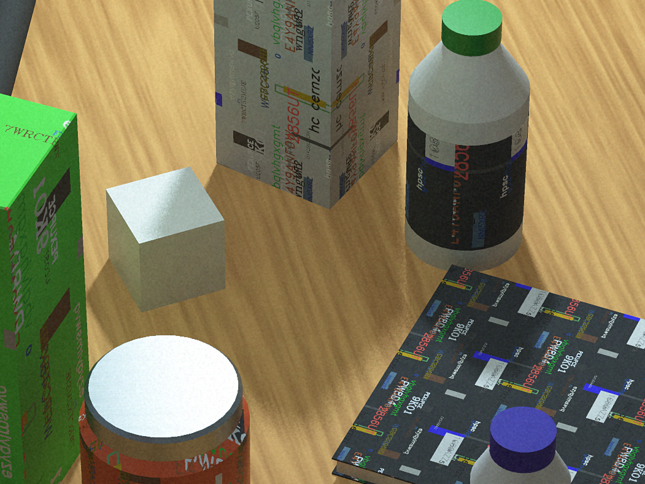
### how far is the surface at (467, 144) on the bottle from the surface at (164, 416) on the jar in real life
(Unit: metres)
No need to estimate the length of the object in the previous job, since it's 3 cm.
0.27 m

